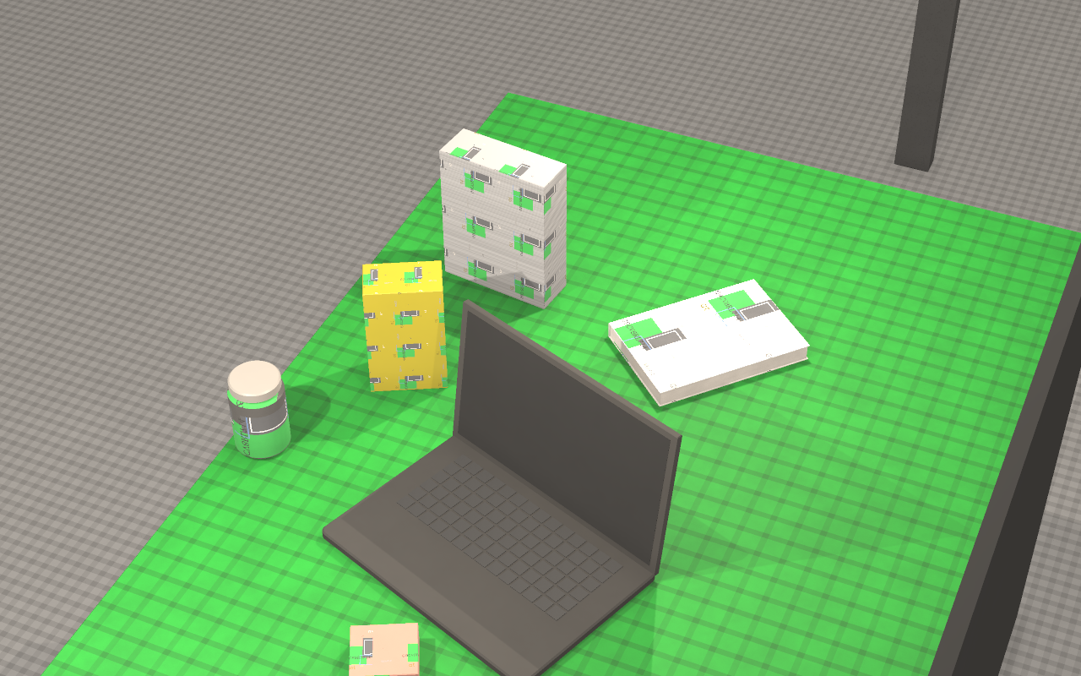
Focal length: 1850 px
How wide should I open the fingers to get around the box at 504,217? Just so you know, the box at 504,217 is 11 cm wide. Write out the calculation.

Actual span = 11.0 cm (as stated)
No estimate is needed, so the answer is 11.0 cm.
